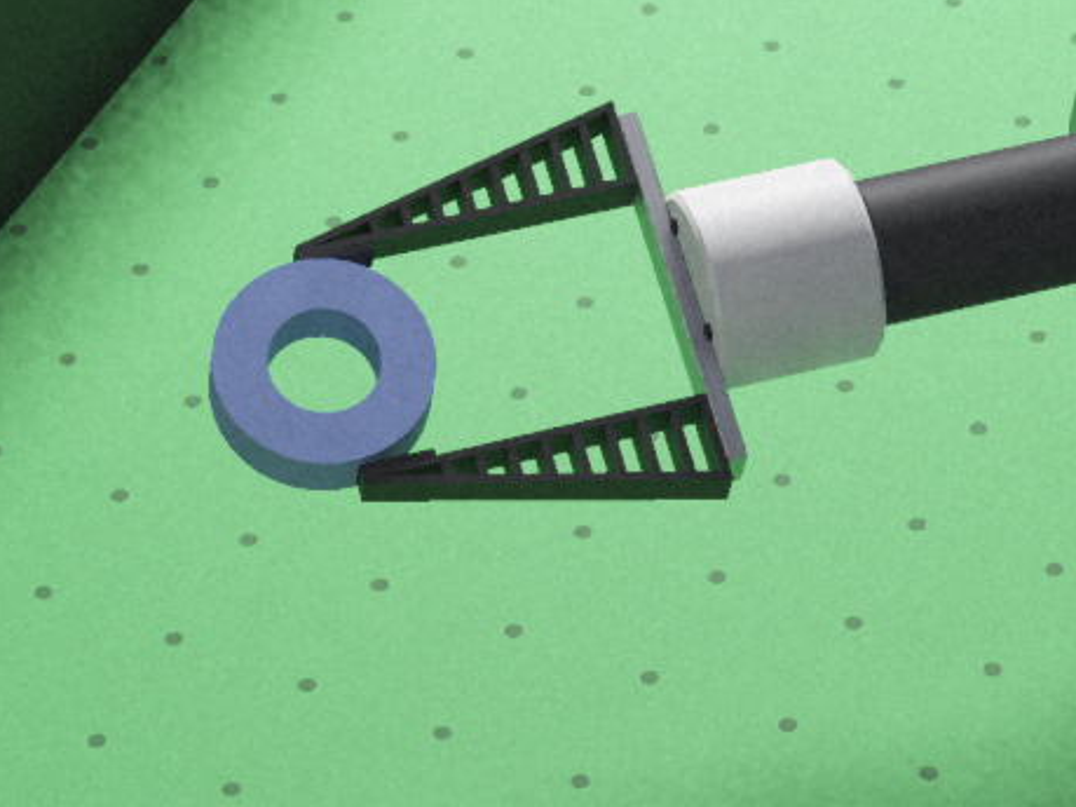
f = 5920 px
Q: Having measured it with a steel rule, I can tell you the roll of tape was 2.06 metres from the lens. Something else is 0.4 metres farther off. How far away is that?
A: That would be 2.46 metres.
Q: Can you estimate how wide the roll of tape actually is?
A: 0.08 metres wide.
